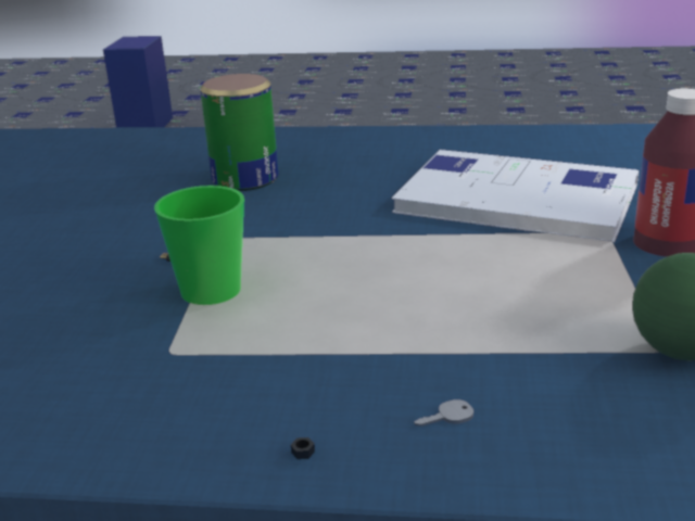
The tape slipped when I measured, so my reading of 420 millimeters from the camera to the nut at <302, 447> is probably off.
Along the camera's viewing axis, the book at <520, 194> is 844 millimeters out.
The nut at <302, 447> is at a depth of 539 millimeters.
